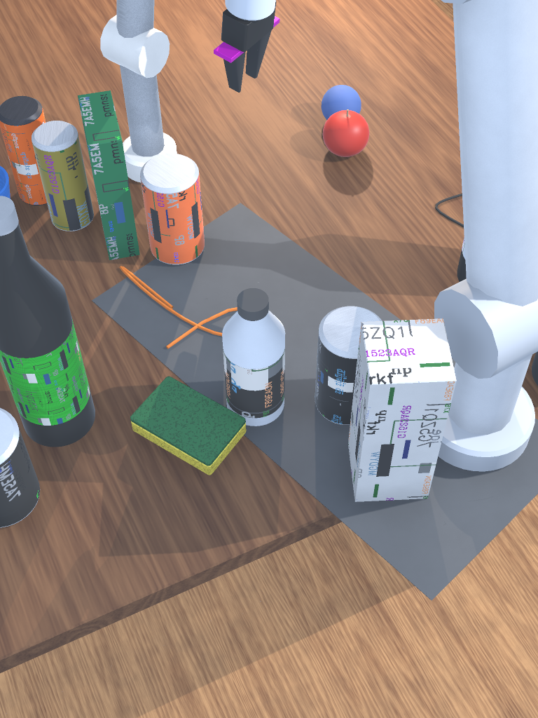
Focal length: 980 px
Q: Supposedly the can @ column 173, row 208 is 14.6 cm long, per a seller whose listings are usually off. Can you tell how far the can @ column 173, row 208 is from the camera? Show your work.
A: True size ~ 13.1 cm
Endpoints: (168, 153), (176, 264)
Size in pixels = sqrt((176 - 168)**2 + (264 - 153)**2) = 111 px
Depth = focal length * true size / size in pixels = 980 * 13.1 / 111 = 115.7 cm
